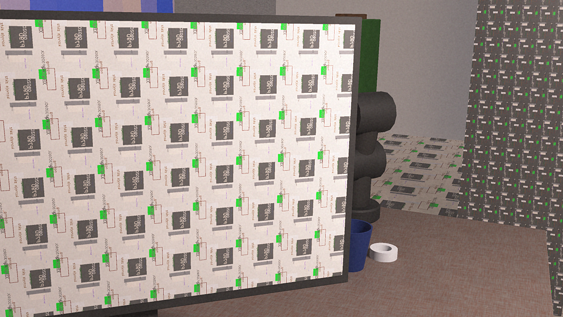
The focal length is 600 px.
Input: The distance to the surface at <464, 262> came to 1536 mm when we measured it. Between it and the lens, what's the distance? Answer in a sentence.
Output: The camera is 1536 mm from the surface at <464, 262>.
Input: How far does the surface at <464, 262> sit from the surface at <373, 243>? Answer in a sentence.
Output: I get 249 mm.
